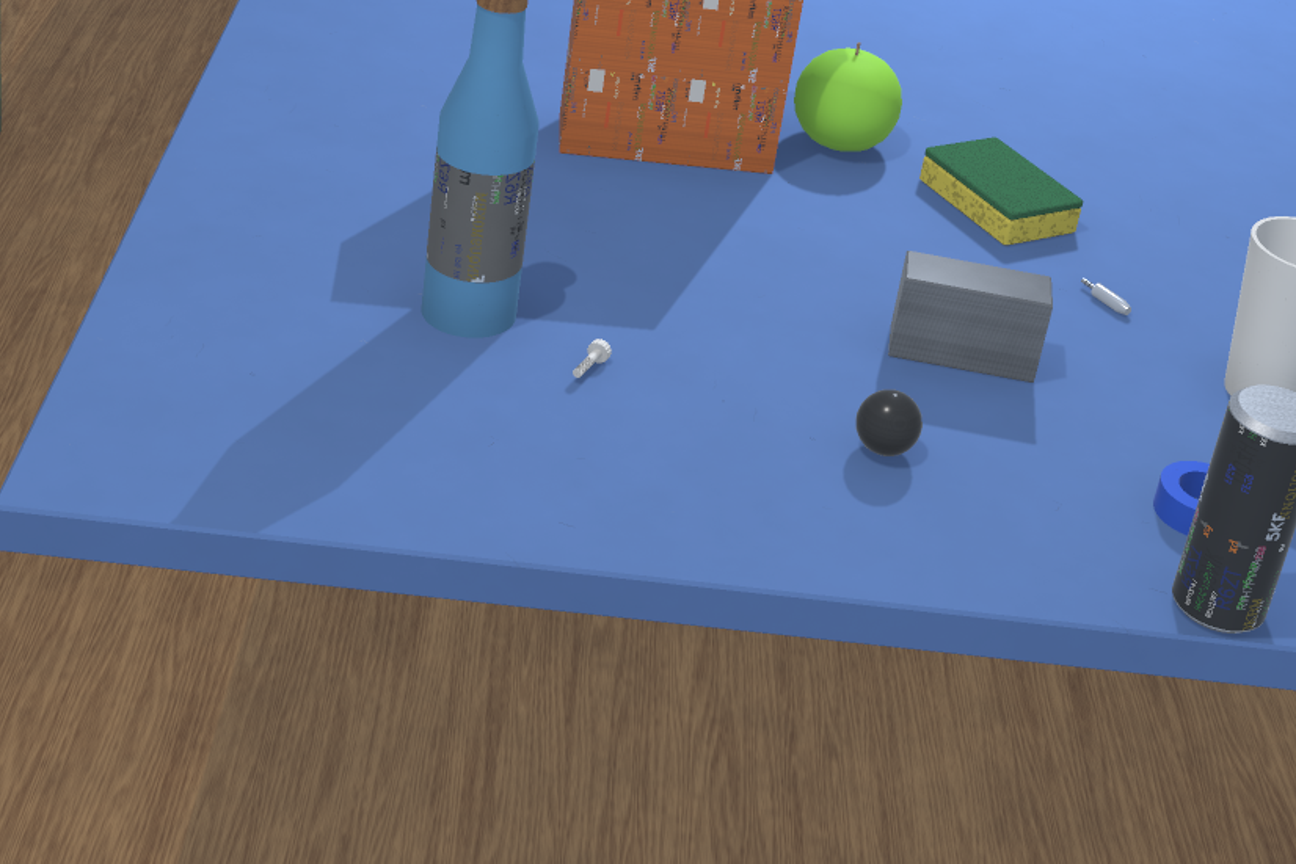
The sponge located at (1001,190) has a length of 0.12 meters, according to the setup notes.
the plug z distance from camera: 1.53 meters
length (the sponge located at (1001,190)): 0.12 meters
